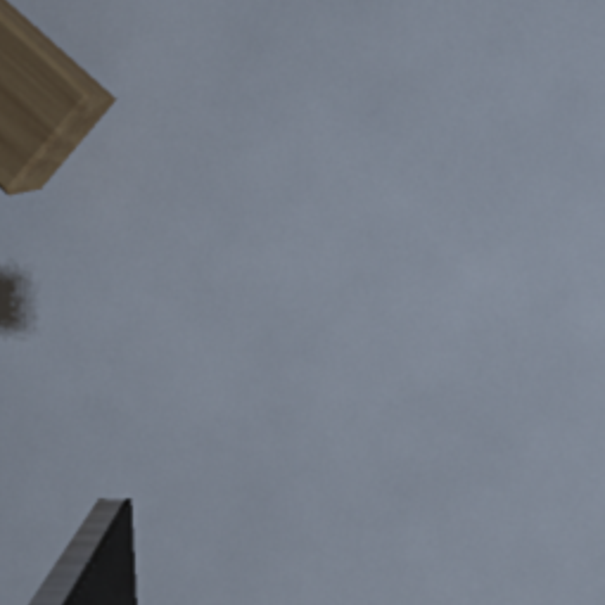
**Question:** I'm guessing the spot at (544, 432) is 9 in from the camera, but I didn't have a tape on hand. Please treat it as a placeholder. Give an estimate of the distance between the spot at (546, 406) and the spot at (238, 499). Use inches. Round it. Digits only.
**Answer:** 4

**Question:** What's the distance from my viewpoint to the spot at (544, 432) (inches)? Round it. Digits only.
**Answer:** 11

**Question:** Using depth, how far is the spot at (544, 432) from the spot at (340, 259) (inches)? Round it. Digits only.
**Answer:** 4

